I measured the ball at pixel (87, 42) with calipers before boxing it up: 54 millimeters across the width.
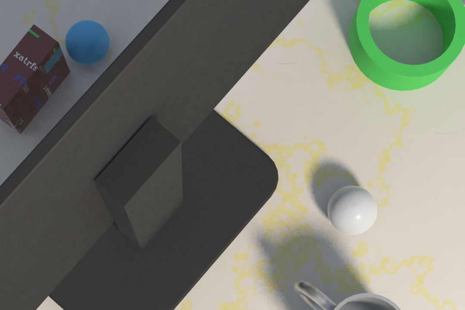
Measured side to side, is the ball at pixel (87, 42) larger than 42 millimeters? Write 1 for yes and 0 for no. 1
